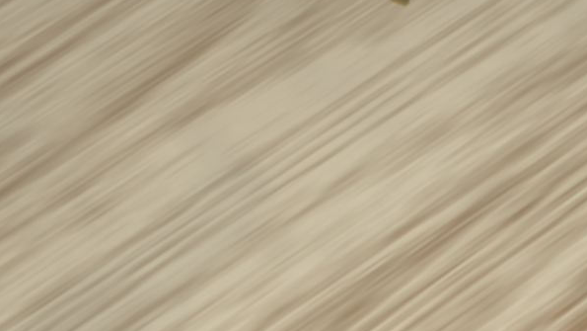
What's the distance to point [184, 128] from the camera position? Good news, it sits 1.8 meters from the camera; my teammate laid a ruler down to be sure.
1.8 meters
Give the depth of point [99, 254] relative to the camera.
1.76 meters
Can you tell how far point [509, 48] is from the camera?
1.83 meters
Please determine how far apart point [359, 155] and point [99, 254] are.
0.12 meters
